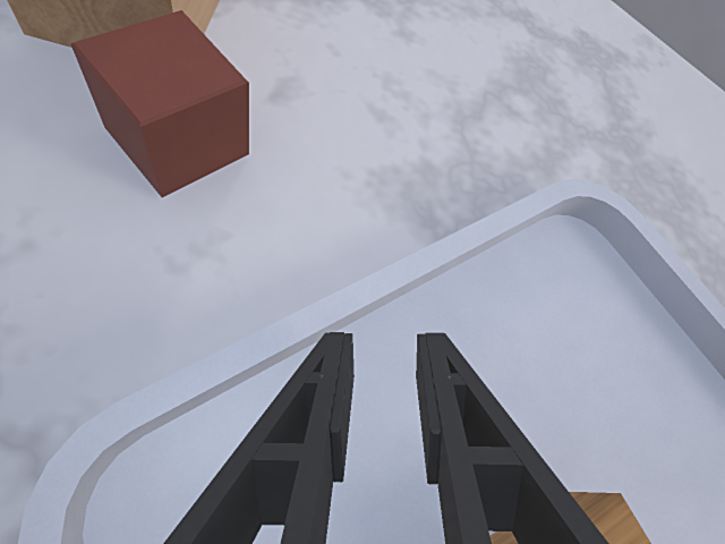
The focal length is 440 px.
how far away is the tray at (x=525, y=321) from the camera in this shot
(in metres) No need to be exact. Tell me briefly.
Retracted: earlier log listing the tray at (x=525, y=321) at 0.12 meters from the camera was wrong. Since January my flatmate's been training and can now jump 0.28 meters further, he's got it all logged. Measured from the camera, the tray at (x=525, y=321) is 0.15 meters away.
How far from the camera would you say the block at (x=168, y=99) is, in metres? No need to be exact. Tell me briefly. The distance from the camera to the block at (x=168, y=99) is 0.12 meters.
